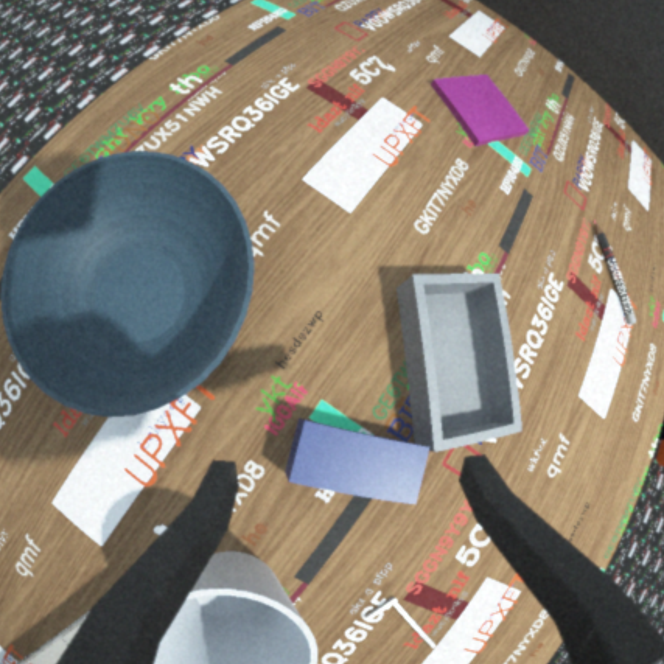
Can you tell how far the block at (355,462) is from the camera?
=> 0.211 m.
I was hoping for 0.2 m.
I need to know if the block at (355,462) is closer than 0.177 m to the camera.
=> No.
